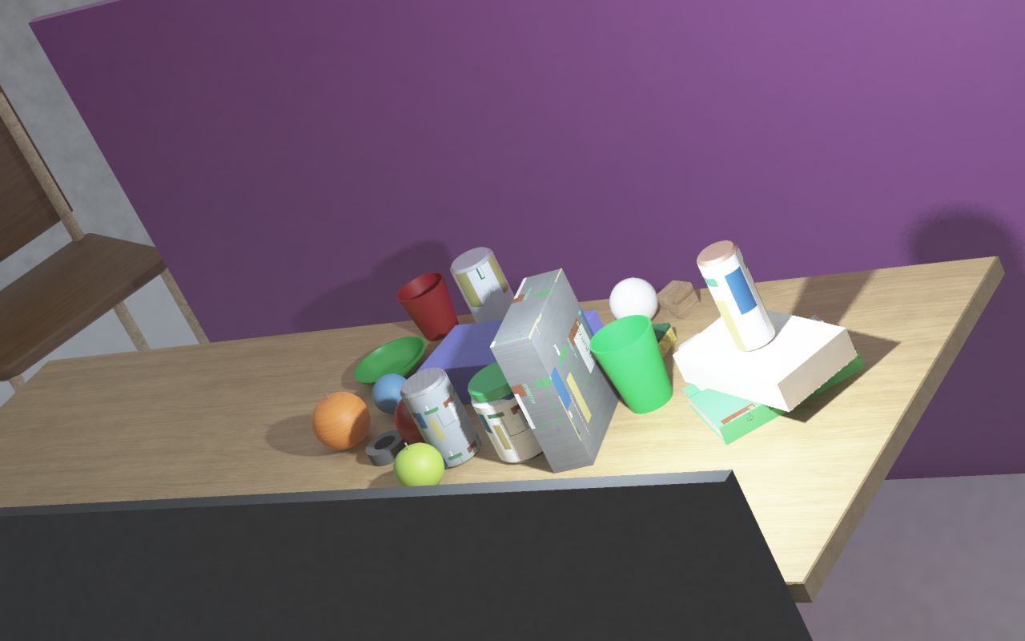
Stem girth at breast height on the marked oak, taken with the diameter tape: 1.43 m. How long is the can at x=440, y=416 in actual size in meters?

0.13 m

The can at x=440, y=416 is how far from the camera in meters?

3.03 m

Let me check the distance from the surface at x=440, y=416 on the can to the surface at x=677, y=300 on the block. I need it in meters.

0.37 m

